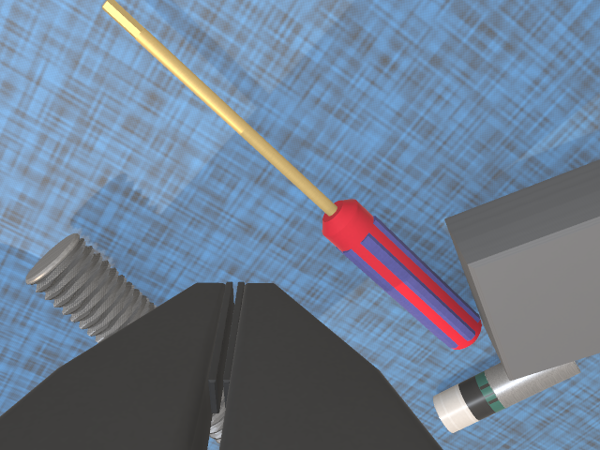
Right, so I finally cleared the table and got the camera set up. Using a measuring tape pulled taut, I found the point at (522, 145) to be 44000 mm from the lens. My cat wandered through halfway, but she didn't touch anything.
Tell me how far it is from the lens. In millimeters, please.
It looks closer to 155 mm, so I'd double-check that 44000 mm.
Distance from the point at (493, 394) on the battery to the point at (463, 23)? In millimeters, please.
~124 mm
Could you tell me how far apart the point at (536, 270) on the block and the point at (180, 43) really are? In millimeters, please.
~112 mm
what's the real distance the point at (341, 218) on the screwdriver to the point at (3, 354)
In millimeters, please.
~134 mm
